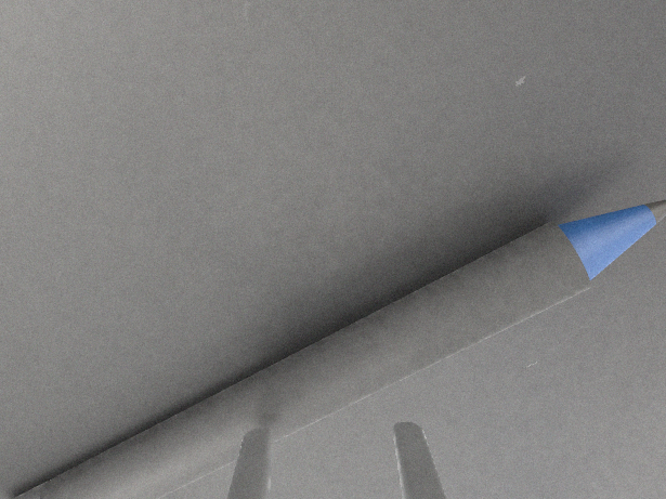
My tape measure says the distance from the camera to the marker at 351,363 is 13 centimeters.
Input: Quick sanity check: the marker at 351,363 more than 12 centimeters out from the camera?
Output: yep
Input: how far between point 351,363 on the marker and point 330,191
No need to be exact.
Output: approx. 4 centimeters
